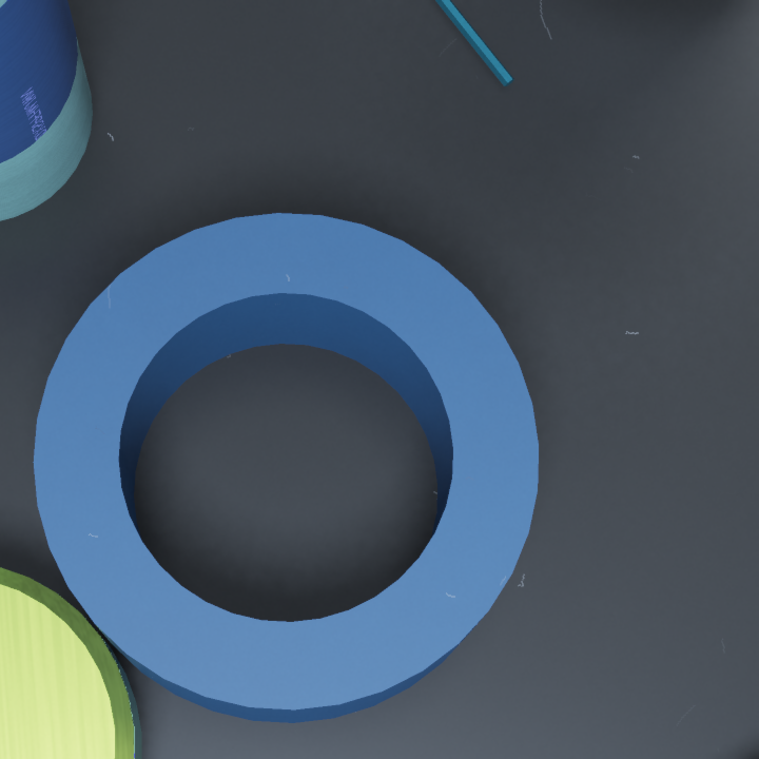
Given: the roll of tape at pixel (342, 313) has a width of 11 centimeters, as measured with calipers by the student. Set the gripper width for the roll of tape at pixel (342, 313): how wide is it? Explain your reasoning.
True size ~ 11.0 cm (as stated)
So the width is 11.0 cm.
